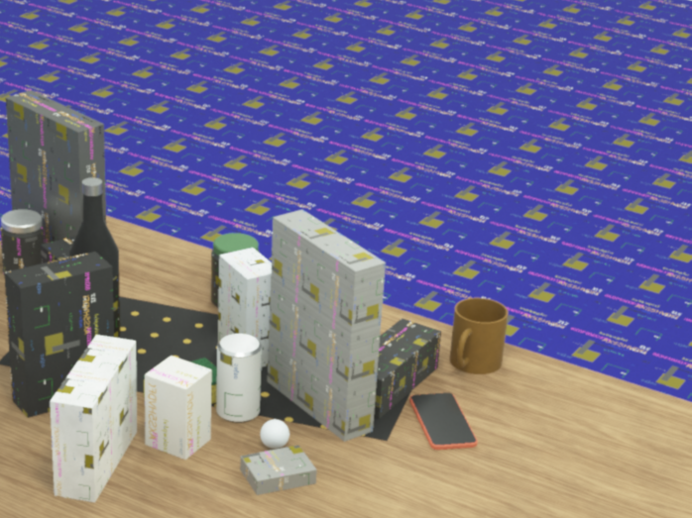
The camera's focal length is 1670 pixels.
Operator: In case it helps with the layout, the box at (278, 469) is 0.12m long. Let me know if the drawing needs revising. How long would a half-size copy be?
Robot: It works out to 0.06m.
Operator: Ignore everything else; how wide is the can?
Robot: 0.08m wide.
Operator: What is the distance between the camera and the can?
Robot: That's 3.03m.
